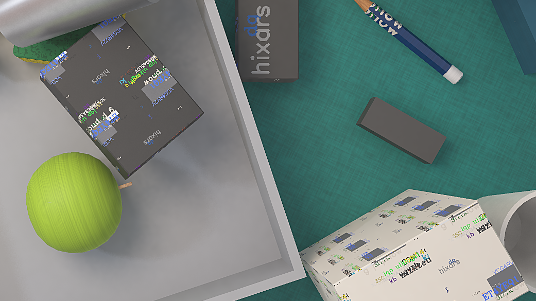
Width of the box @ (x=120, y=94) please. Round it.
~4 inches
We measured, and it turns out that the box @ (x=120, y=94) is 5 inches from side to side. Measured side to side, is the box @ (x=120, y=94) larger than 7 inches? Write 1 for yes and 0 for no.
0
